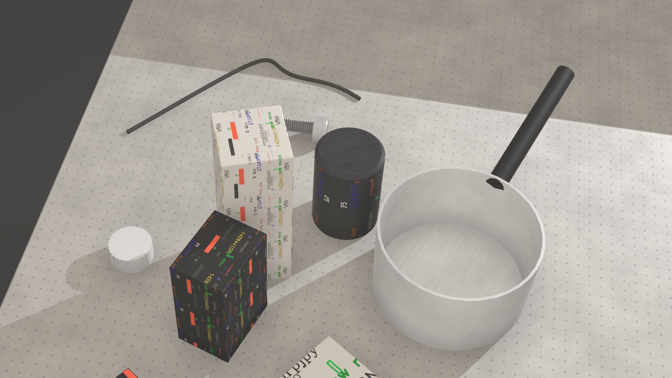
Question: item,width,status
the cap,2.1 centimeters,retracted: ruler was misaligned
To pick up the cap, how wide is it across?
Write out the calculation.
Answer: Distance from the camera ≈ 110.9 cm
Edge pixels: (109, 252), (152, 246)
Size in the image = √((152 - 109)² + (252 - 246)²) = 43 px
Focal length ≈ 1050 px
Physical size = distance from the camera · size in the image / focal length = 110.9 · 43 / 1050 = 4.5 cm
